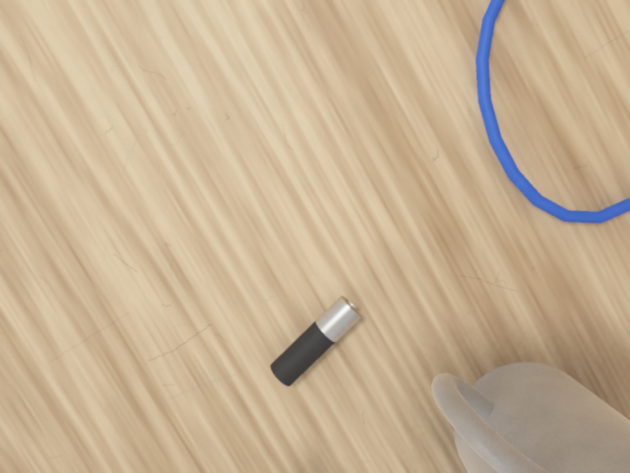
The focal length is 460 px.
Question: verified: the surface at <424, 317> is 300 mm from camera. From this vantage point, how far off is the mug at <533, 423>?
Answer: 236 mm.

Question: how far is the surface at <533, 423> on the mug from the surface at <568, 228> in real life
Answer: 126 mm.

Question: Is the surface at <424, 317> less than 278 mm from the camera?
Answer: No.

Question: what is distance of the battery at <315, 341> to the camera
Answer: 284 mm.

